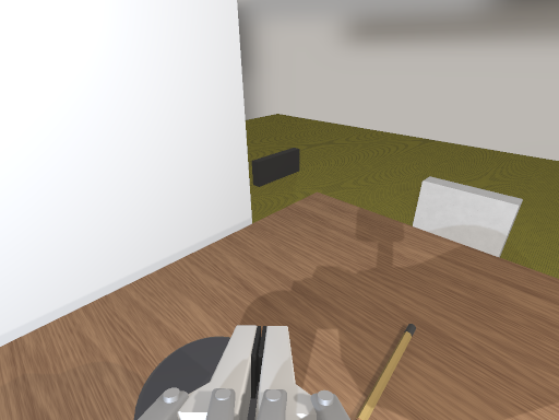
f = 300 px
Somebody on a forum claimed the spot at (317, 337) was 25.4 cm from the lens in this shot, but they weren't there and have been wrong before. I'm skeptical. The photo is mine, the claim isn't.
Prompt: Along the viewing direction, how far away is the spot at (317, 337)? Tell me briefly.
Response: Roughly 32 cm from the viewpoint.

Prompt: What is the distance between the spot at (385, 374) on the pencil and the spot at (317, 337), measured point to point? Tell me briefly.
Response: approx 7.5 cm

